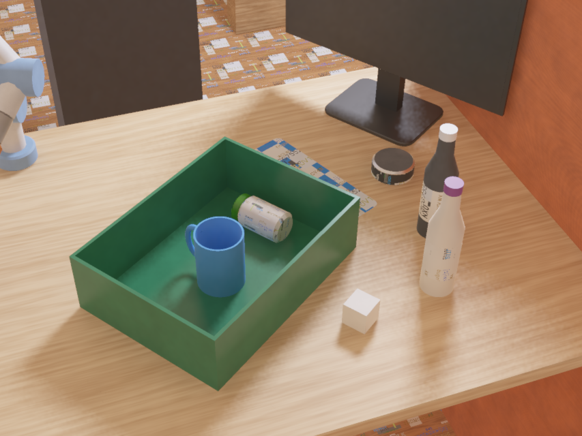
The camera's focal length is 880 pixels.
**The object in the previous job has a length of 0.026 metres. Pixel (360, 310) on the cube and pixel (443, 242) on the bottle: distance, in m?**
0.17 metres.

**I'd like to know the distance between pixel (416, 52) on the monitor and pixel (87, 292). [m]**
0.82 metres.

